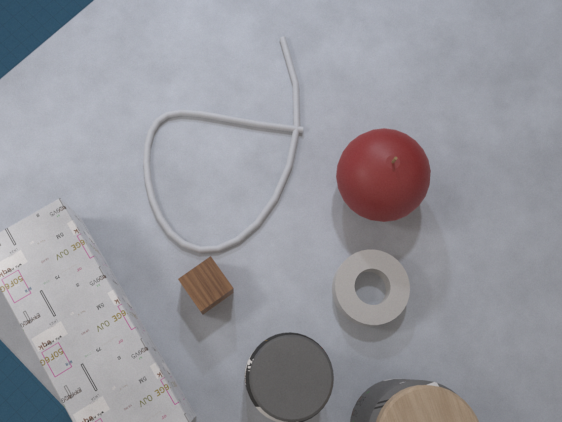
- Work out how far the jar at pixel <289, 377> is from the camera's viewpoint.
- about 18 in
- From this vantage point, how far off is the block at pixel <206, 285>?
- about 21 in
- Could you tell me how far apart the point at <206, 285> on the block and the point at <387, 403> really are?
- about 7 in
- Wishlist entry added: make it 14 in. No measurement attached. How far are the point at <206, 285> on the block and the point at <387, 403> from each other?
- about 7 in
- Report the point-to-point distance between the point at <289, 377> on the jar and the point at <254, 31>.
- about 14 in
